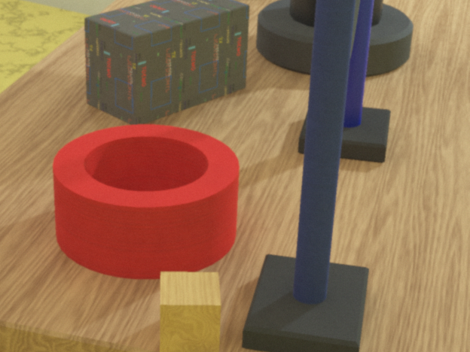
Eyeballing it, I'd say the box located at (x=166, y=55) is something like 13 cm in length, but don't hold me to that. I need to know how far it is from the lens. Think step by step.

Actual span ≈ 13.9 cm
Opposite edges: (85, 78), (247, 36)
Span in the image = √((247 - 85)² + (78 - 36)²) = 167 px
Focal length ≈ 990 px
Distance = focal length · actual span / span in the image = 990 · 13.9 / 167 = 82.4 cm
